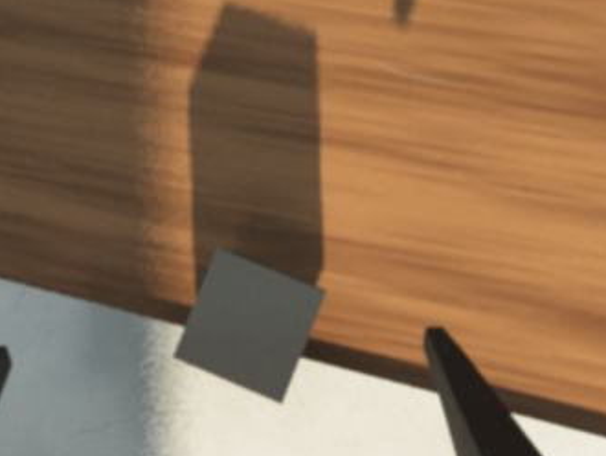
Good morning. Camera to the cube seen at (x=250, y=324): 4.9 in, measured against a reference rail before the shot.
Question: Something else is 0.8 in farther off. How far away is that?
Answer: 5.7 in

